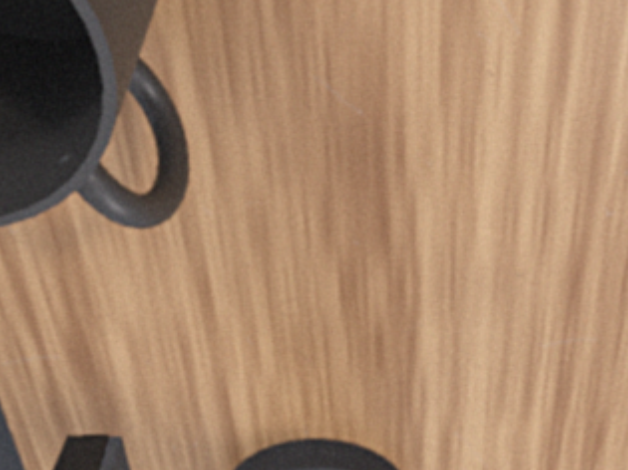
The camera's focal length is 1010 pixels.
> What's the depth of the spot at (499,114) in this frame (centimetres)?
35.5
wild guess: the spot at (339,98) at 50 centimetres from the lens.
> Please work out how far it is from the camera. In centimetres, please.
35.4
